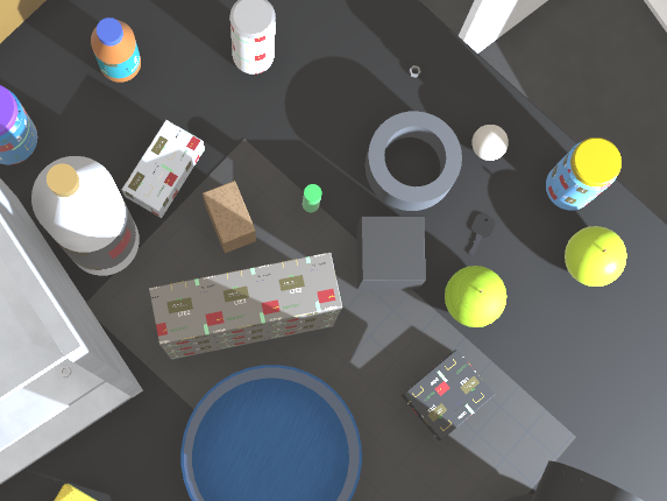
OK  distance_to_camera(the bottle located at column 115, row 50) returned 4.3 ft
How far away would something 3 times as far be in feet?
12.9
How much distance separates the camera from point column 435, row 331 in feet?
4.5
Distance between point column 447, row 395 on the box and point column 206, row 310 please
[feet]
1
